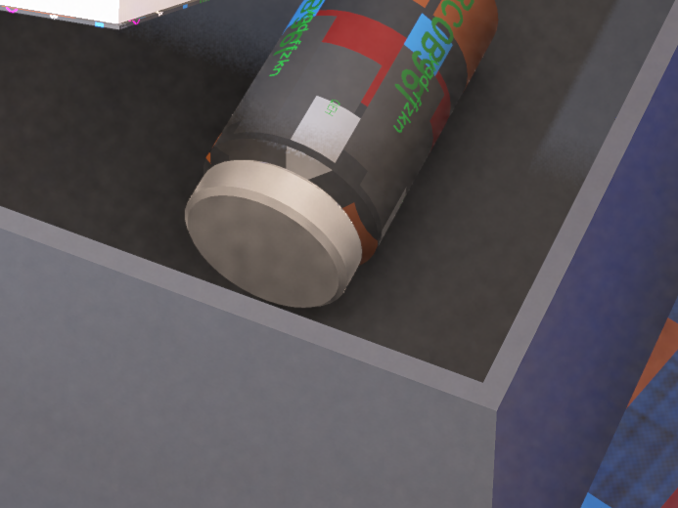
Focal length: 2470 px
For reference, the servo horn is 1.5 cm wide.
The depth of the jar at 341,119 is 76.6 cm.
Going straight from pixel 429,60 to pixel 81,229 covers 12.9 cm.
